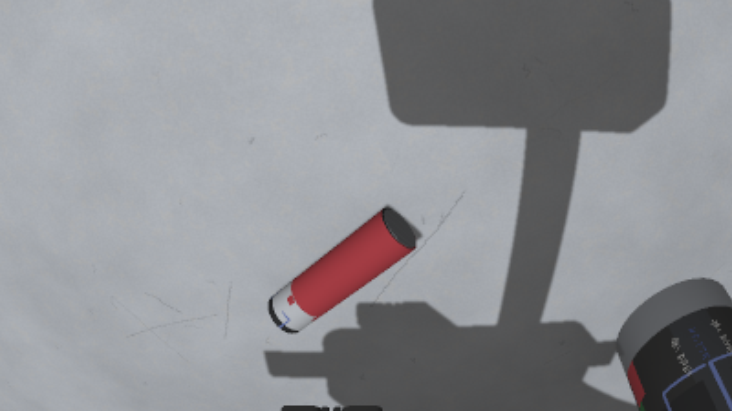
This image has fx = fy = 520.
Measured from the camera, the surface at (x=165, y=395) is 8 inches away.
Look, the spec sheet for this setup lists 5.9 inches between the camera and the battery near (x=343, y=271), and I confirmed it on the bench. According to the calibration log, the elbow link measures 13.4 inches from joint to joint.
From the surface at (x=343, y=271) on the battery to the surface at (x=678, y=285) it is 5.1 inches.
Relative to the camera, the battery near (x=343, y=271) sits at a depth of 5.9 inches.
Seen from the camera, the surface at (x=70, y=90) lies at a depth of 5.1 inches.
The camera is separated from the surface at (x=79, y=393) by 8.7 inches.
